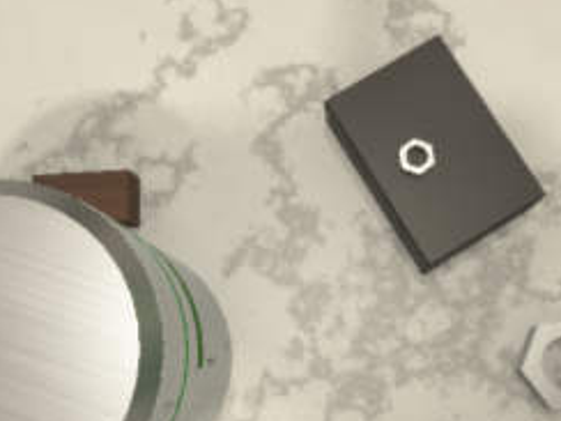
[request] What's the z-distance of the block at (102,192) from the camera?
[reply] 11.3 inches.
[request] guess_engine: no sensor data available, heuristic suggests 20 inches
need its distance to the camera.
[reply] 11.3 inches.
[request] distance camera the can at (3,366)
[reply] 7.2 inches.
